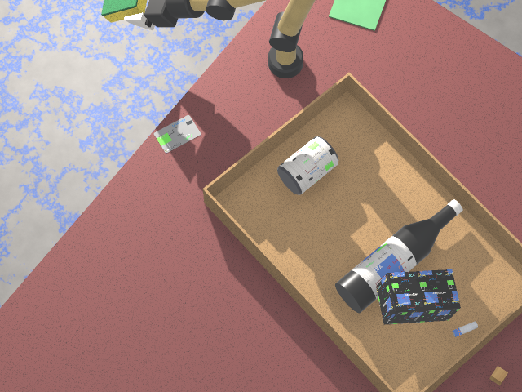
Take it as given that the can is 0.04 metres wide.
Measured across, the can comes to 0.04 metres.
